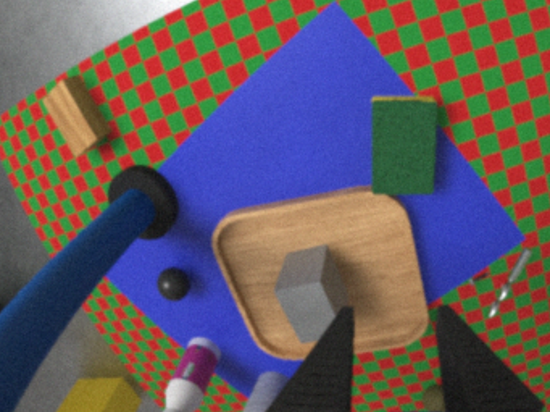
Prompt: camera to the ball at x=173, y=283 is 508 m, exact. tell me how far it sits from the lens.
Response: I think there's been a mix-up: it looks like 508 mm, not 508 m.

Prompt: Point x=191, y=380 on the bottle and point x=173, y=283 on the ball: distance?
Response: 131 mm.

